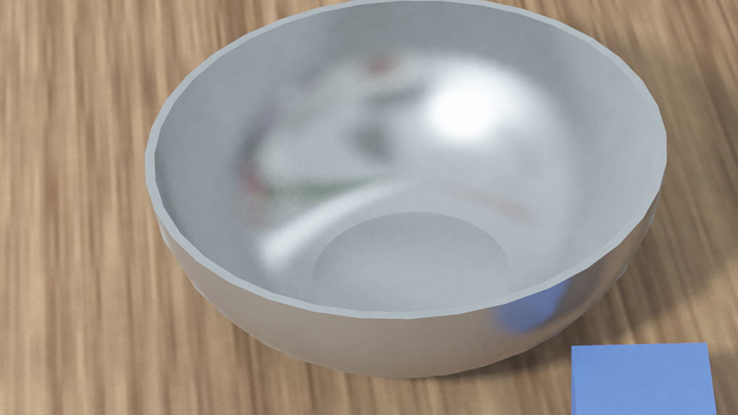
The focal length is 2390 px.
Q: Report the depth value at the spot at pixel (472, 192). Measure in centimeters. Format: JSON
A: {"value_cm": 81}
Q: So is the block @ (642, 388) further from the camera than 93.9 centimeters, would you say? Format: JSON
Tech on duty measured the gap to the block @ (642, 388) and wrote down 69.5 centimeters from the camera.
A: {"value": false}
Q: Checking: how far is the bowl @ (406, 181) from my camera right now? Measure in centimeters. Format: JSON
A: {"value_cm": 81.6}
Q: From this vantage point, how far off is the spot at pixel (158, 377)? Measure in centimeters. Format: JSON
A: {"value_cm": 75.7}
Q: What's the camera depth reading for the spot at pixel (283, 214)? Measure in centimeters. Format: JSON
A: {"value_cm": 80.1}
